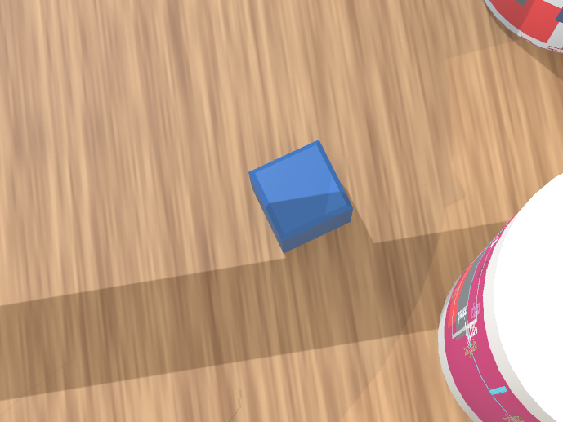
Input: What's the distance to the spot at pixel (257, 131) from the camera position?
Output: 32.5 centimetres
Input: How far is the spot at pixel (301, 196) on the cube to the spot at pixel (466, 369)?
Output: 6.9 centimetres
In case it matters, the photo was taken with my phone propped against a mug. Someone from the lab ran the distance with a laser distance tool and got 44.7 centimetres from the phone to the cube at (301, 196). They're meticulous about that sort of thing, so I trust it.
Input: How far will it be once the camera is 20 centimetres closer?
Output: 24.7 centimetres
